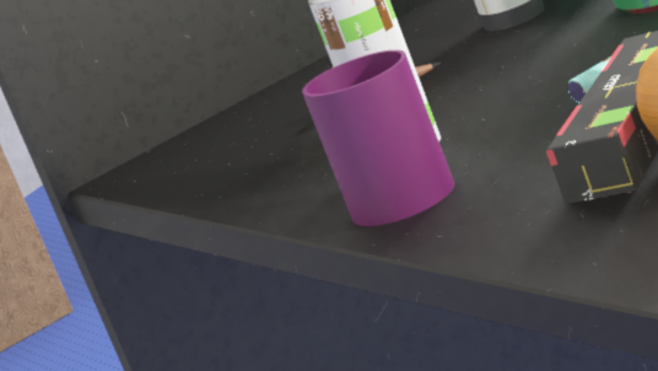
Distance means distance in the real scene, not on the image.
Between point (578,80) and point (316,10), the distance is 18.8 centimetres.
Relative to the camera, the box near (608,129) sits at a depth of 114.3 centimetres.
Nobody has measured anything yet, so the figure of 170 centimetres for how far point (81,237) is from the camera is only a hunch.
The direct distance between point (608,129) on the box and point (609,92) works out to 7.1 centimetres.
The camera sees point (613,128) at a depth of 114.2 centimetres.
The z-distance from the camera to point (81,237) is 163.6 centimetres.
